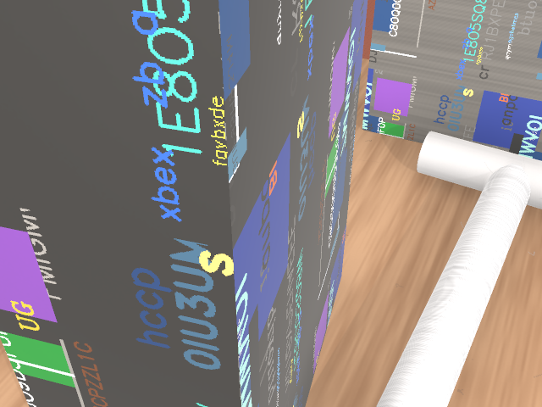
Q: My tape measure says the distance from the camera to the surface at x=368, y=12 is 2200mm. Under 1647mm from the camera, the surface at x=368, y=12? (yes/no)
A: no
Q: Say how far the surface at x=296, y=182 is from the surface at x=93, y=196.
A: about 46mm
